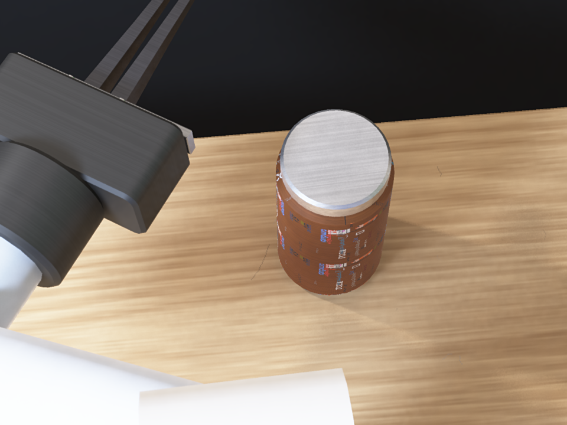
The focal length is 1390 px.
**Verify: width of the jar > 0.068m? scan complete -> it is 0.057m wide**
No.

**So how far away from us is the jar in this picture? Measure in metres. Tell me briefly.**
Depth: 0.664m.

